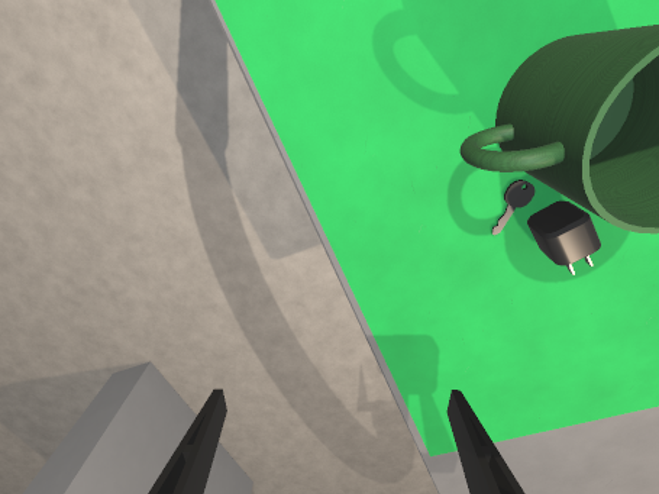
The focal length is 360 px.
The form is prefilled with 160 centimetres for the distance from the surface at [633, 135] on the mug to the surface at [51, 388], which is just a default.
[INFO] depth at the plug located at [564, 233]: 23.3 centimetres
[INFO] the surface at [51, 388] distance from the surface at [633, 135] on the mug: 197.7 centimetres
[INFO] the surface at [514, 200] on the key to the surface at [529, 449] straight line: 30.5 centimetres
